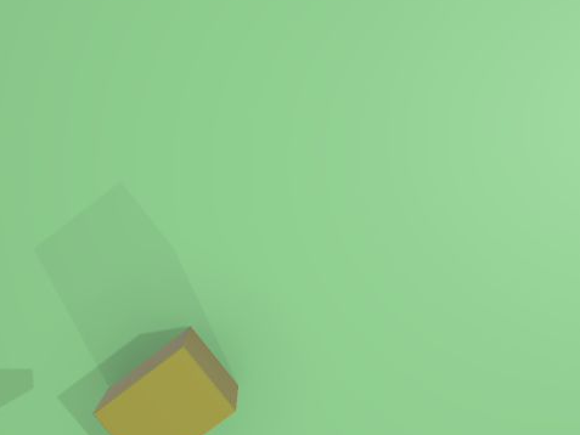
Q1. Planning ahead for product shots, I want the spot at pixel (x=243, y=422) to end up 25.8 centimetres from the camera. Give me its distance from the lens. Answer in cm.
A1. Around 28.4 centimetres

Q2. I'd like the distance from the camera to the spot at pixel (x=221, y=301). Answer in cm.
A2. Around 27.8 centimetres

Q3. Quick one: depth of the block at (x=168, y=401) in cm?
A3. Around 25.3 centimetres

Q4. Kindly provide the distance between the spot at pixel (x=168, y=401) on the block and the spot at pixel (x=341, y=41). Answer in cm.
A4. Around 15.3 centimetres

